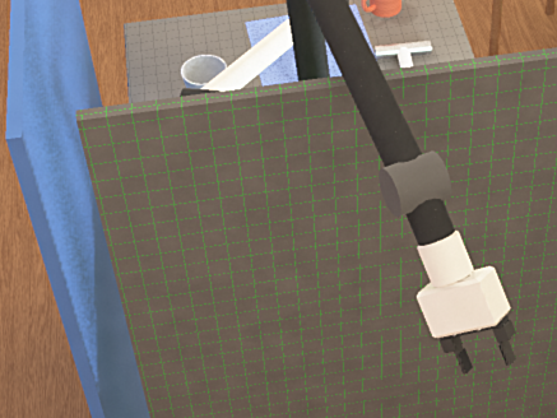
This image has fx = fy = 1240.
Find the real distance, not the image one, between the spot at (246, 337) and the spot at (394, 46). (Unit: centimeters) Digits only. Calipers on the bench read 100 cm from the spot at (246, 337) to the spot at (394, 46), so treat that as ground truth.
100

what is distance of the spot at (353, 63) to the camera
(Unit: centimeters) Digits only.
195

